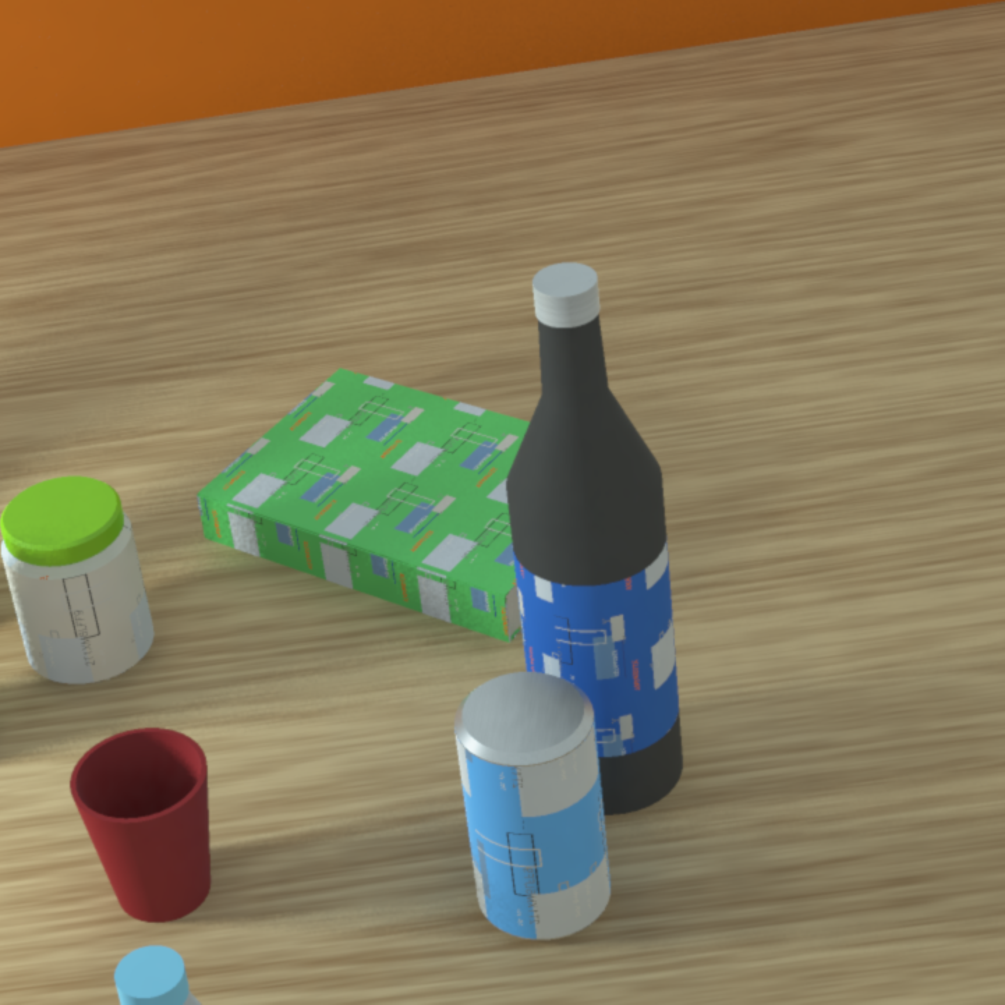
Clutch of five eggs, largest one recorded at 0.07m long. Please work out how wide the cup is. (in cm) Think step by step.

Depth ≈ 127.1 cm
Endpoints: (85, 827), (208, 823)
Size in the image = √((208 - 85)² + (827 - 823)²) = 123 px
Focal length ≈ 2570 px
True size = depth × size in the image / focal length = 127.1 × 123 / 2570 = 6.1 cm
